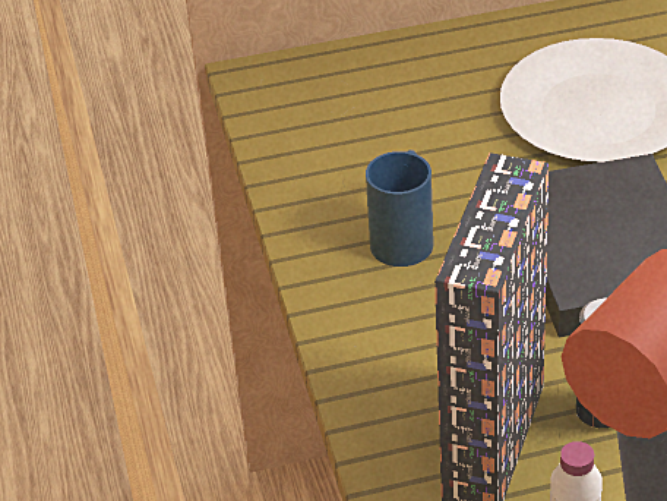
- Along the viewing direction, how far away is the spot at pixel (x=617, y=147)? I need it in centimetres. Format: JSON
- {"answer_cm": 222}
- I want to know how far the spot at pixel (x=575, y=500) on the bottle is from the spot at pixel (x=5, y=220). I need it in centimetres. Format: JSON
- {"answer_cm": 177}
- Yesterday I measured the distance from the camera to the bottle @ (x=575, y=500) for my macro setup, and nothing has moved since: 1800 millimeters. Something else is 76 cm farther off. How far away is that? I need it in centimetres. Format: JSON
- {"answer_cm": 256}
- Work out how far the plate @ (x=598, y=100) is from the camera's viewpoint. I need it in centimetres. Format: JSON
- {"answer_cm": 235}
